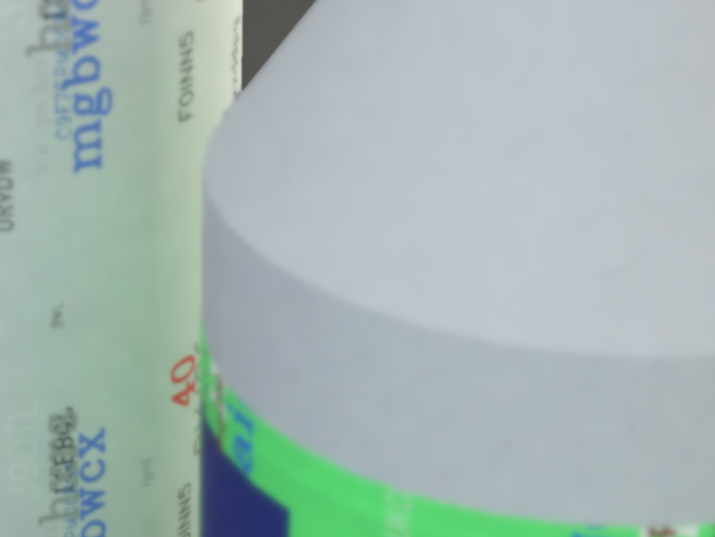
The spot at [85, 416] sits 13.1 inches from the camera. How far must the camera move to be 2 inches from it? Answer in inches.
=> 11.1 inches
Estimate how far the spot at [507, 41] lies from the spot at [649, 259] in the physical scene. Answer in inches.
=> 0.9 inches
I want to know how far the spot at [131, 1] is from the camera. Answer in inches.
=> 12.2 inches
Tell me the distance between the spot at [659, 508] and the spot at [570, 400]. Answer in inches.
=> 0.5 inches
